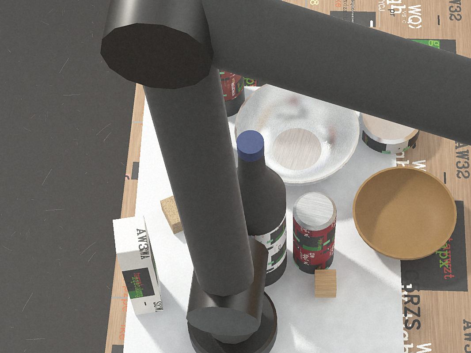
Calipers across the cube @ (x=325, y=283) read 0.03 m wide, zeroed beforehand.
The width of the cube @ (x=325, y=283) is 0.03 m.
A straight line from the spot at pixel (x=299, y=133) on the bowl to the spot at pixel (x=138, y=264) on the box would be 0.39 m long.
